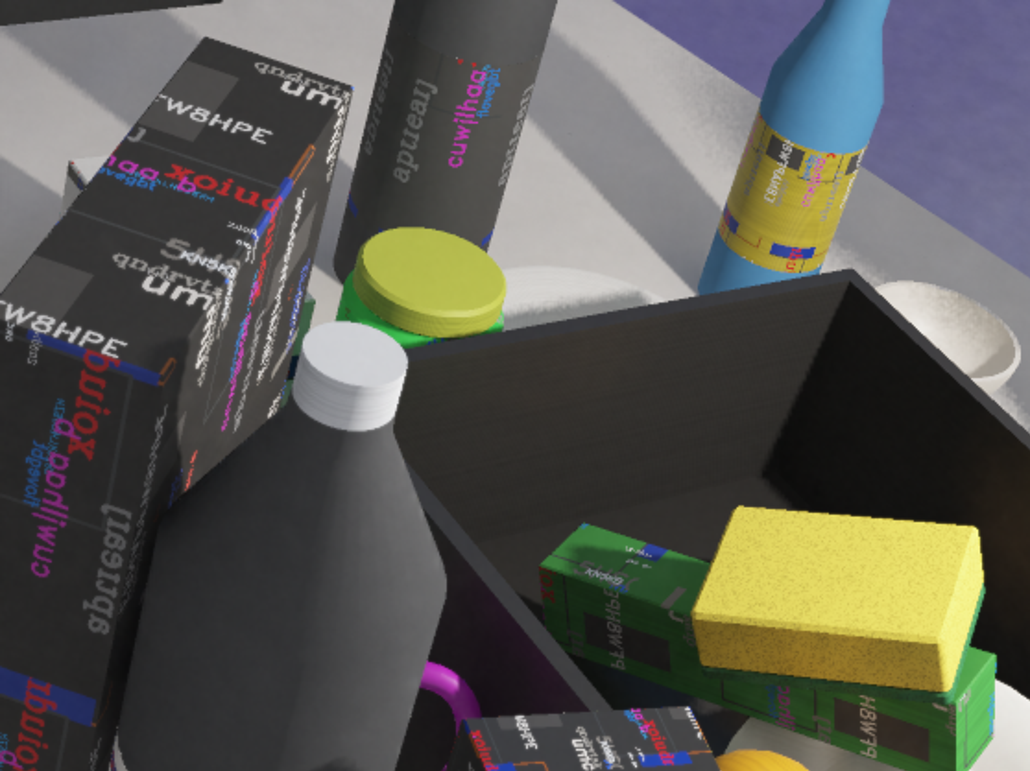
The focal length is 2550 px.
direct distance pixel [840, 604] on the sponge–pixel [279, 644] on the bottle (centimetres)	32
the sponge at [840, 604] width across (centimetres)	7
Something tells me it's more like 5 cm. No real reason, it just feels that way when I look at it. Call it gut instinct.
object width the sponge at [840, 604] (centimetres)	7
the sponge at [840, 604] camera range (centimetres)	98
